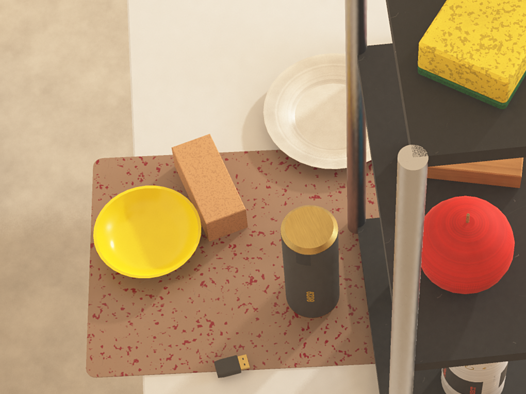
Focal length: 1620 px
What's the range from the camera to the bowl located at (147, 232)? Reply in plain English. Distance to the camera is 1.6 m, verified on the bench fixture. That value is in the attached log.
The camera is separated from the bowl located at (147, 232) by 1.6 m.

